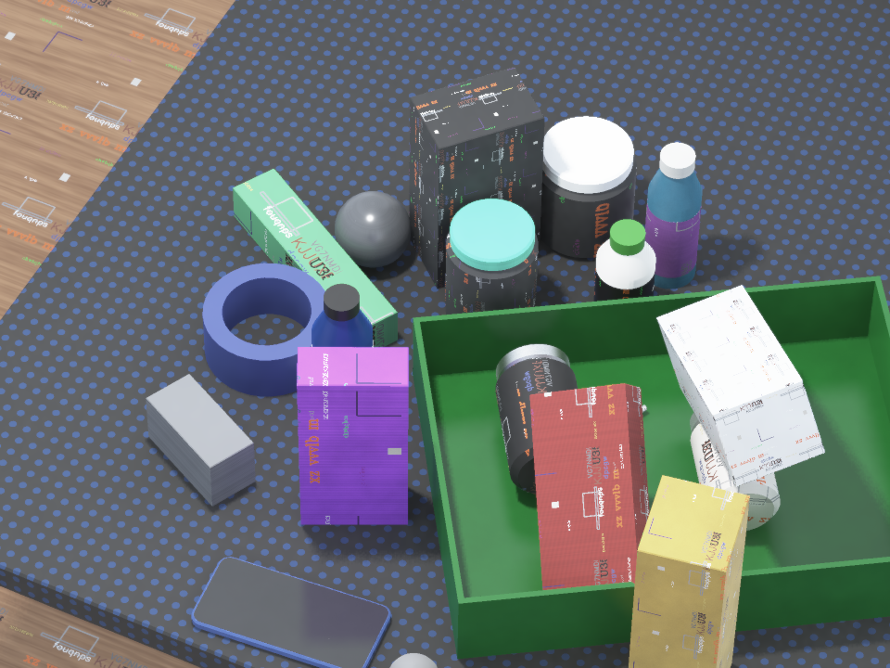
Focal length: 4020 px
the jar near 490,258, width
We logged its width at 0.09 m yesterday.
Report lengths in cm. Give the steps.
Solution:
True size = 9.0 cm (given)
Answer: 9.0 cm
